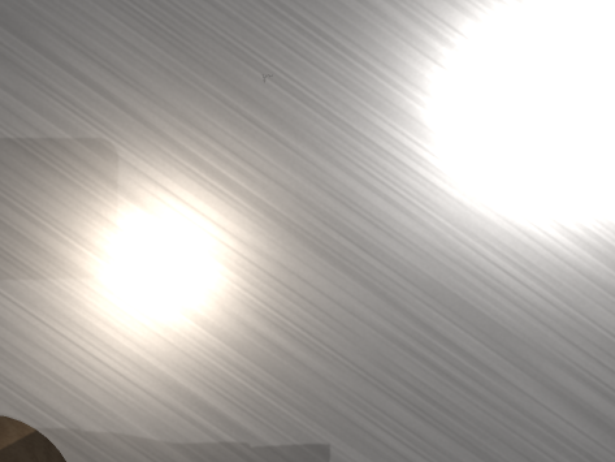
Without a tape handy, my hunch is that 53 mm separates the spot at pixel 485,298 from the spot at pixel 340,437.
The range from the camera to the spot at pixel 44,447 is 118 mm.
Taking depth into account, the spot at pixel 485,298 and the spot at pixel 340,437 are 41 mm apart.
